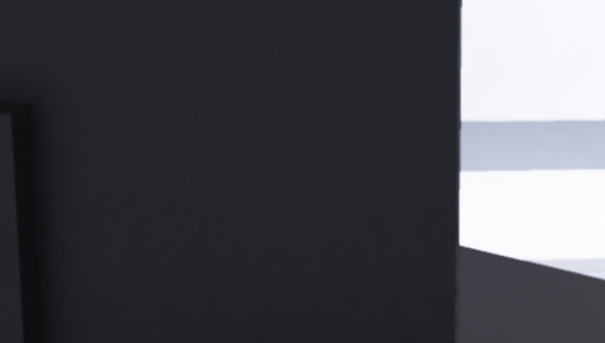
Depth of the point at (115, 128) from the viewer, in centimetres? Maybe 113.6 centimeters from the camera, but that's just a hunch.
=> The distance between the lens and the point at (115, 128) is 110.8 centimeters.
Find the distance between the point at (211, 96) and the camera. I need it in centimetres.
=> The distance between the lens and the point at (211, 96) is 108.5 centimeters.
